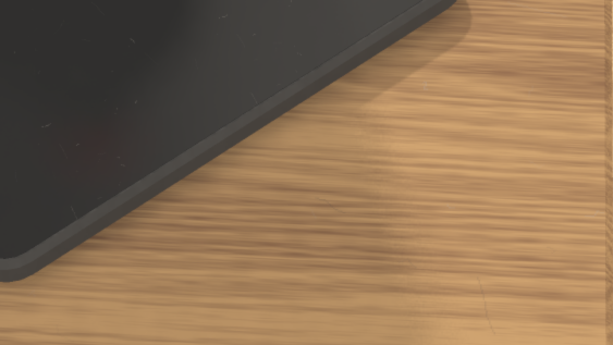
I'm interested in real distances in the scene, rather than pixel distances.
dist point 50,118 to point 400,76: 3 in
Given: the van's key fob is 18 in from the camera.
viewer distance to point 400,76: 25 in
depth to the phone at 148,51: 25 in
